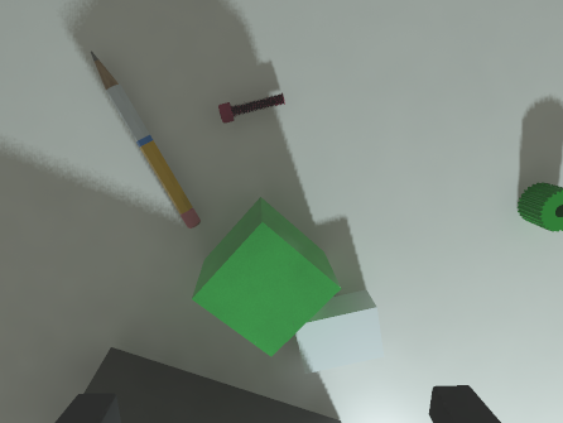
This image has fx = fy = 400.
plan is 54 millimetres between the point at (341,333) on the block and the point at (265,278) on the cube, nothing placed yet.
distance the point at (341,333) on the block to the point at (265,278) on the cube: 71 millimetres
